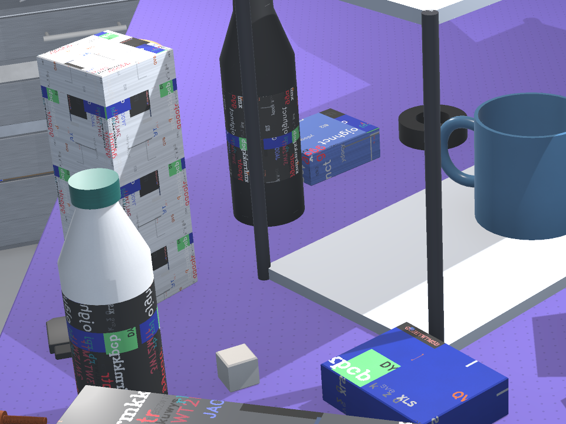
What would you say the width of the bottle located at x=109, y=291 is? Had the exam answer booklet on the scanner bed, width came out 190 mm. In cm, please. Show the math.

Depth ≈ 87.8 cm
Edges: (61, 290), (153, 278)
Apparent span = √((153 - 61)² + (290 - 278)²) = 93 px
Focal length ≈ 1440 px
Physical span = depth · apparent span / focal length = 87.8 · 93 / 1440 = 5.7 cm
